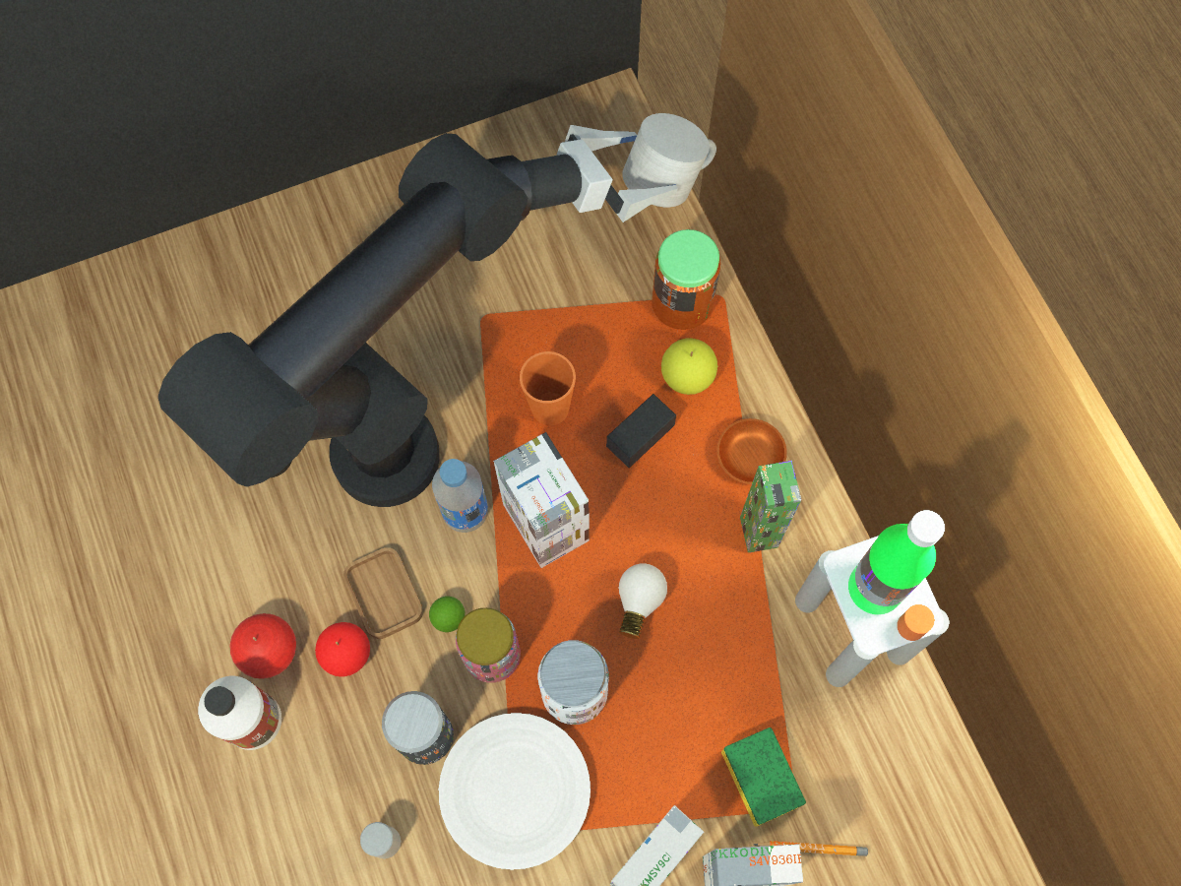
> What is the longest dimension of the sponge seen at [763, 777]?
Around 0.09 m
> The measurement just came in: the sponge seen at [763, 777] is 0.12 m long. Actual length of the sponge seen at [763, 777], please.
0.12 m
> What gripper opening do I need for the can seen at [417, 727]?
Around 0.08 m
